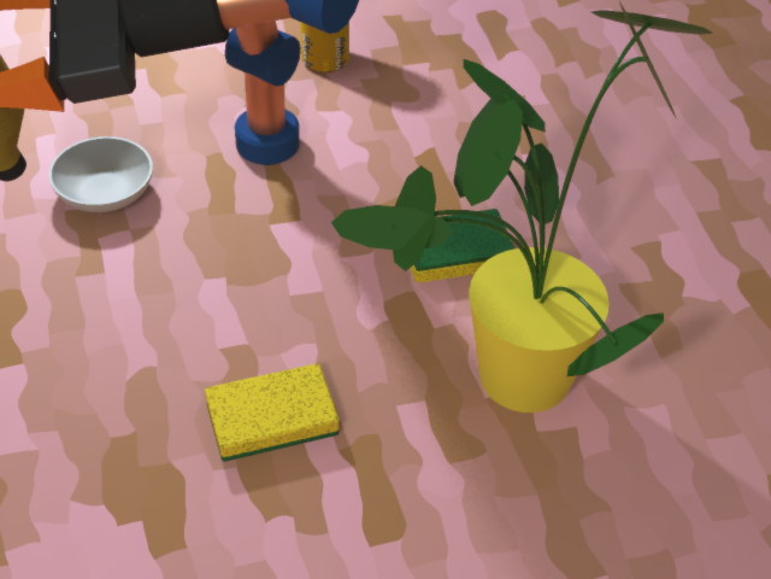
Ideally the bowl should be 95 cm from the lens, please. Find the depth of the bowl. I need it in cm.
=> About 142 cm.
